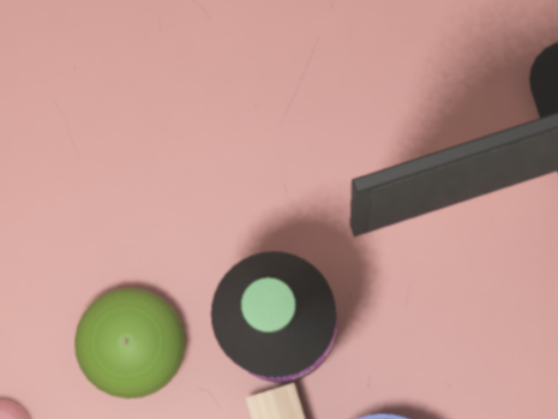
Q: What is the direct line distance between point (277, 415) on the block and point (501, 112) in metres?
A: 0.26 metres
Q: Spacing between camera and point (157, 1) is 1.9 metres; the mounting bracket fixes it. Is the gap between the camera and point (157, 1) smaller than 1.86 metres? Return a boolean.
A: false
